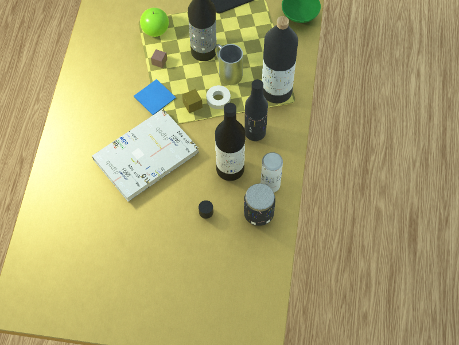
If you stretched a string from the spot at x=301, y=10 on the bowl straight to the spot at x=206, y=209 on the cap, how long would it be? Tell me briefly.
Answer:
Around 0.73 metres, point to point.
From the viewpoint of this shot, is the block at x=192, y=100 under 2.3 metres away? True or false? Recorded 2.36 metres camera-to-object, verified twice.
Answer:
False.
